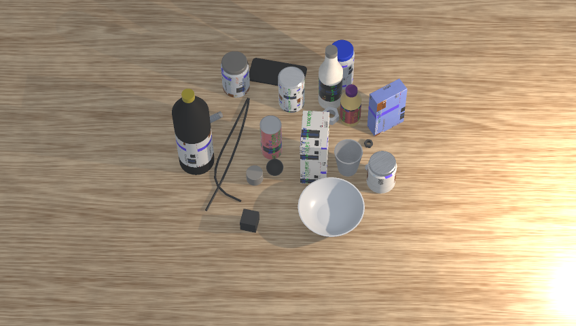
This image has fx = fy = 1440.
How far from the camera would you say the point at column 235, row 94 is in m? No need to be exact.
~3.7 m
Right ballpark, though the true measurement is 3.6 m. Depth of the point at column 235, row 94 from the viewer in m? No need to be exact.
3.6 m
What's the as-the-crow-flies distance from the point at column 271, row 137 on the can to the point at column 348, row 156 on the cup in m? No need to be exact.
~0.2 m
